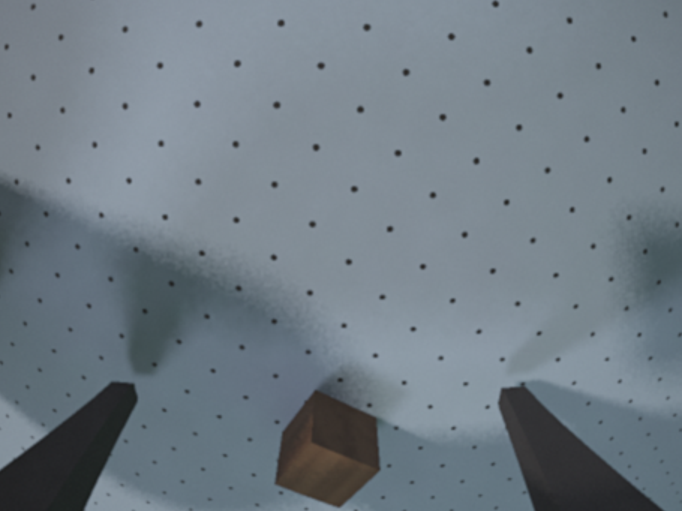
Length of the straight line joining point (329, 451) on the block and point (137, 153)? 7.9 cm
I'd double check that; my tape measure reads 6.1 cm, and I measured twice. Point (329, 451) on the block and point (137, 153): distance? 6.1 cm
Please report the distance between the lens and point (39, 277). 8.1 cm
